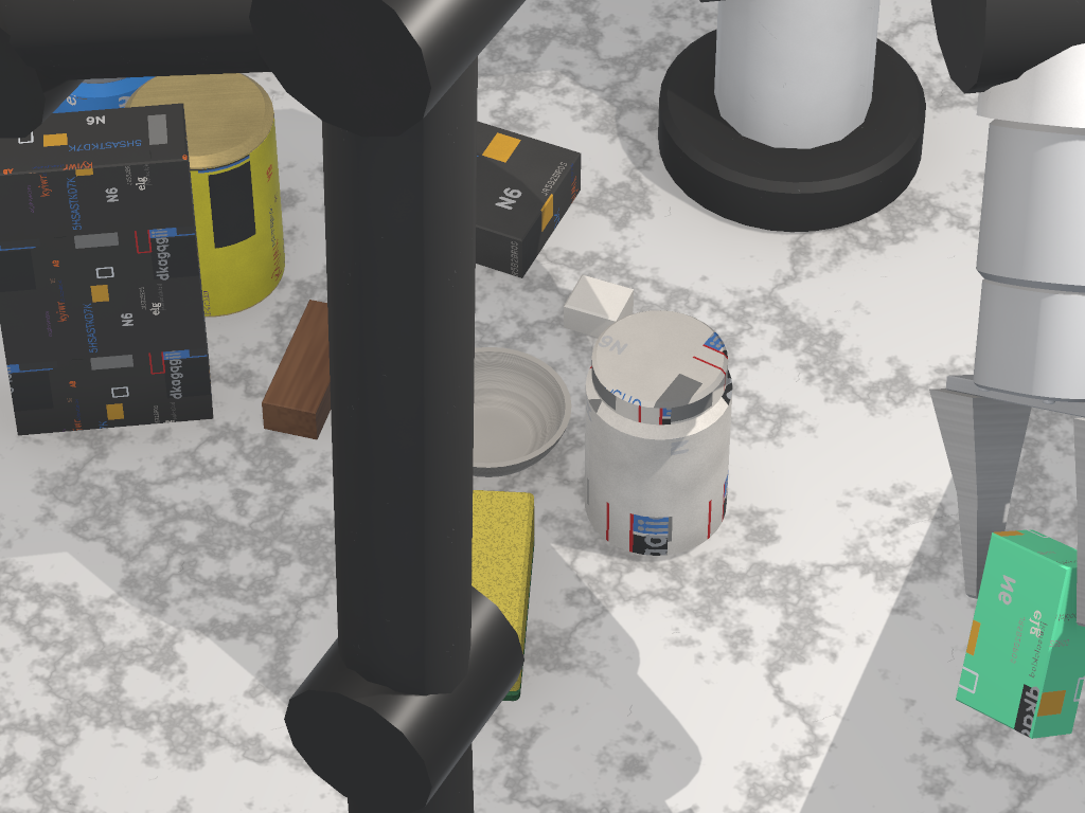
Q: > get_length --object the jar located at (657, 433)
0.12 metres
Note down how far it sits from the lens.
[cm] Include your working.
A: Physical span ≈ 12.0 cm (your figure)
Opposite edges: (652, 555), (662, 310)
Apparent span = √((662 − 652)² + (555 − 310)²) = 245 px
Focal length ≈ 3630 px
Distance from the camera = focal length × physical span / apparent span = 3630 × 12.0 / 245 = 177.8 cm
